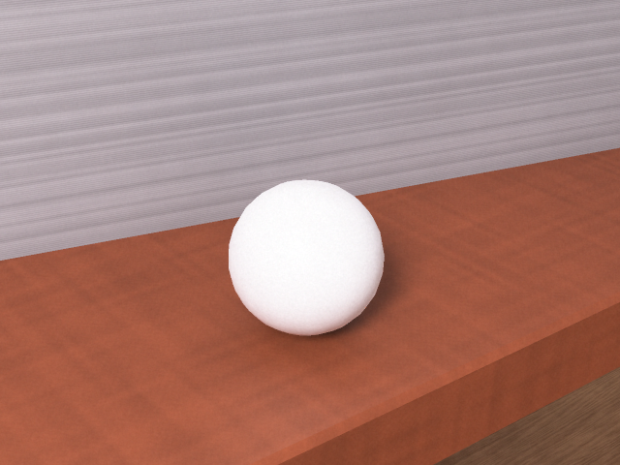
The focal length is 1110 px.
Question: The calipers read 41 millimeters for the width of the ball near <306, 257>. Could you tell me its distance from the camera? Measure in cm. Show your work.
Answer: Actual size ≈ 4.1 cm (as stated)
Edge pixels: (229, 258), (384, 258)
Size in pixels = 384 - 229 = 155 px
Depth = focal length * actual size / size in pixels = 1110 * 4.1 / 155 = 29.4 cm
